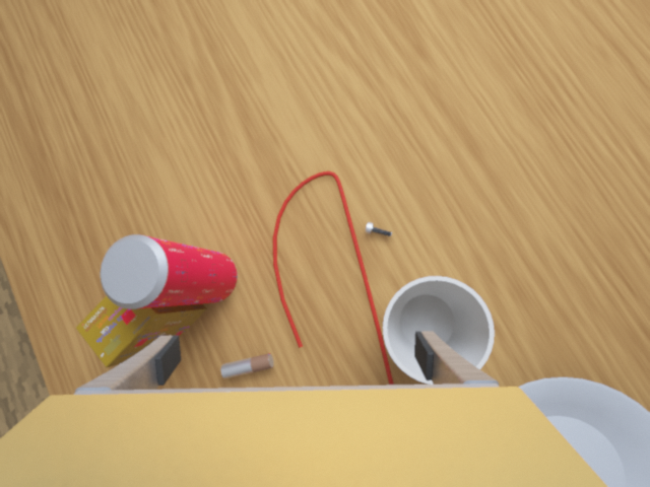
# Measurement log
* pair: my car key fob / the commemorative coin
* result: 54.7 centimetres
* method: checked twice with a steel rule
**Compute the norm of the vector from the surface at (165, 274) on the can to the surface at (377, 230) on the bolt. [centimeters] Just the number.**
19.5

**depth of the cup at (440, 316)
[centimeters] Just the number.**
35.1

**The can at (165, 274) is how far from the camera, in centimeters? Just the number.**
26.3

